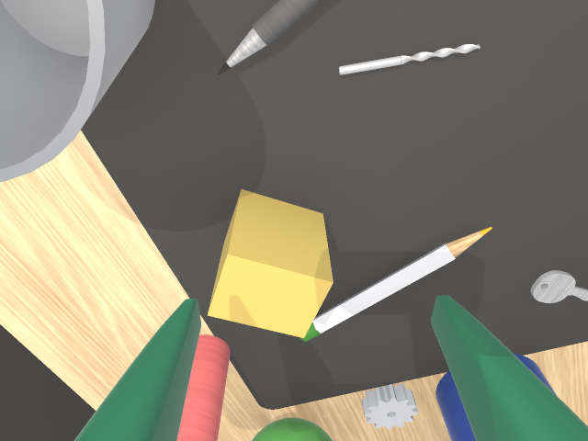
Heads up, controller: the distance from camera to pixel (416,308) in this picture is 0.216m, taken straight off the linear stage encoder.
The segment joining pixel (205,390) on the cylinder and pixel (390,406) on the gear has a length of 0.12m.
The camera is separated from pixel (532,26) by 0.143m.
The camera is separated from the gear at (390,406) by 0.249m.
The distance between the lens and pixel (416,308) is 0.216m.
